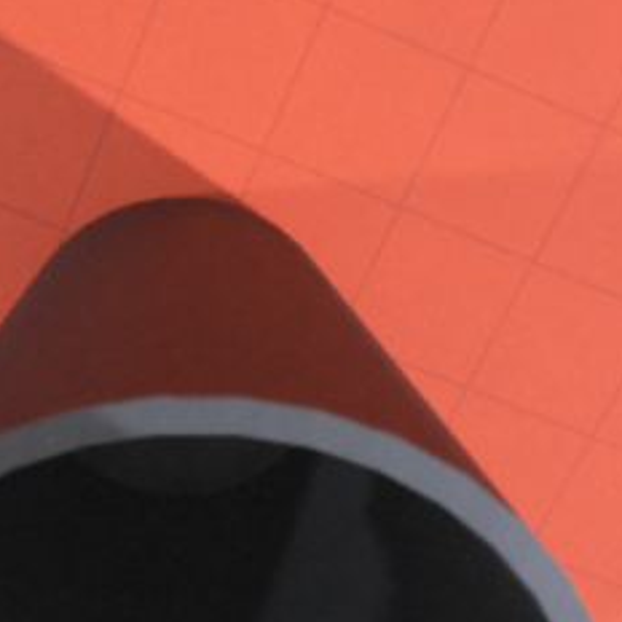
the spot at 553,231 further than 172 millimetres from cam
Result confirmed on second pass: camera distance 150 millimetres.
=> nope
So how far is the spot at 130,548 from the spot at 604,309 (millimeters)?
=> 61
